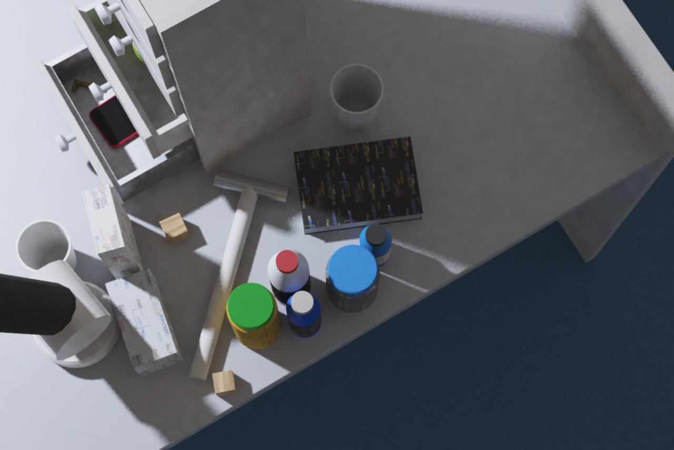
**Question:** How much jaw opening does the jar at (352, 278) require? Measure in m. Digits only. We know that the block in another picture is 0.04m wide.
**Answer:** 0.07

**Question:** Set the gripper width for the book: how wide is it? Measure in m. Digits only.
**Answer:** 0.17

